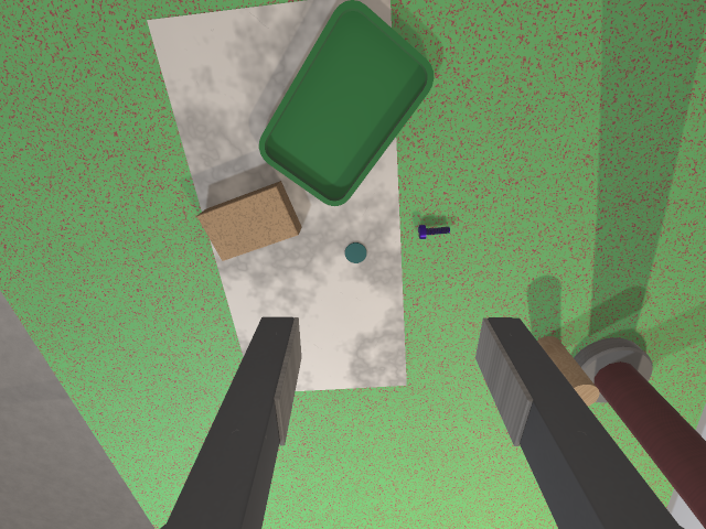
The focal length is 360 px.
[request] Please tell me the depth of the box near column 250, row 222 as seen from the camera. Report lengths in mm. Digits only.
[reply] 362
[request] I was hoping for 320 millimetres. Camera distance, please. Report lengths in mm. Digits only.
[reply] 362
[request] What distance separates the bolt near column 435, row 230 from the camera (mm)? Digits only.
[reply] 378
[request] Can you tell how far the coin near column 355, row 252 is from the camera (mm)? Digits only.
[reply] 399
